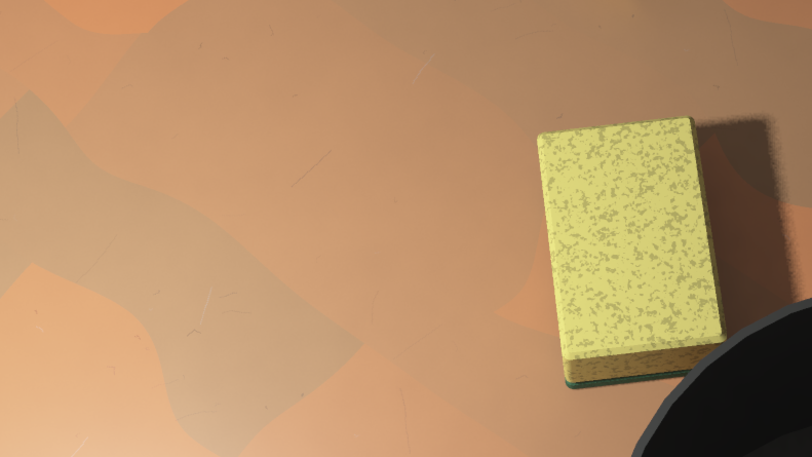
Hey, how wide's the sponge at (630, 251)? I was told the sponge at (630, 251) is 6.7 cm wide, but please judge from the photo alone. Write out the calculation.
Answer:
Distance ≈ 90.6 cm
Edge pixels: (552, 261), (713, 242)
Apparent size = sqrt((713 - 552)^2 + (261 - 242)^2) = 162 px
Focal length ≈ 2460 px
Physical size = distance * apparent size / focal length = 90.6 * 162 / 2460 = 6.0 cm
